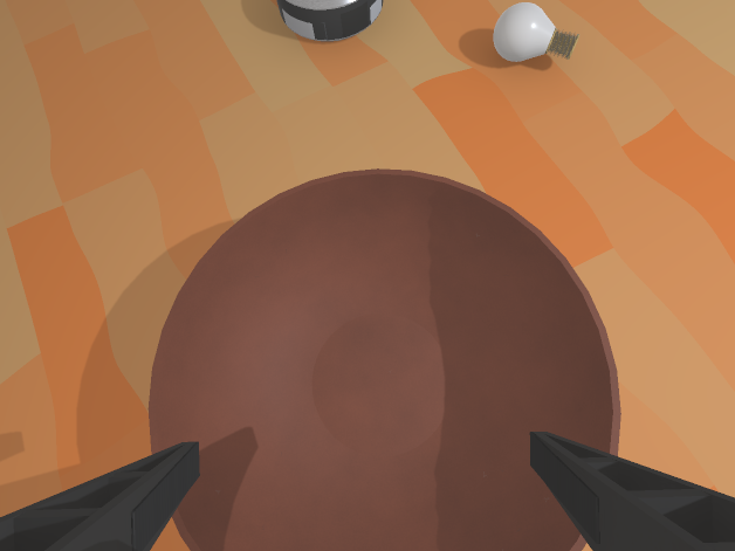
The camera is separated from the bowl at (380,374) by 23.4 cm.
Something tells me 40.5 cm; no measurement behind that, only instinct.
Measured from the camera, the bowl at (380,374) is 23.4 cm away.
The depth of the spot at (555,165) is 27.6 cm.
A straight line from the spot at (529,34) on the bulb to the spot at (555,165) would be 9.1 cm long.
